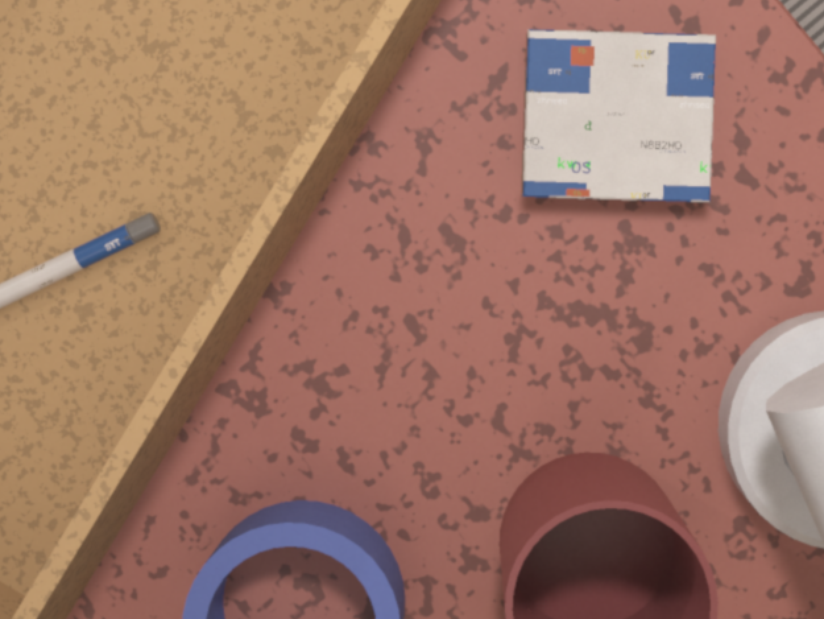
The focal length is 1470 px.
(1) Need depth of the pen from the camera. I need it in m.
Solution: 0.68 meters
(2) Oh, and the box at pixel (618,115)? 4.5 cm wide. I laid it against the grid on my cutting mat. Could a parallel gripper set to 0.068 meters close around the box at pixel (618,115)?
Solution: yes
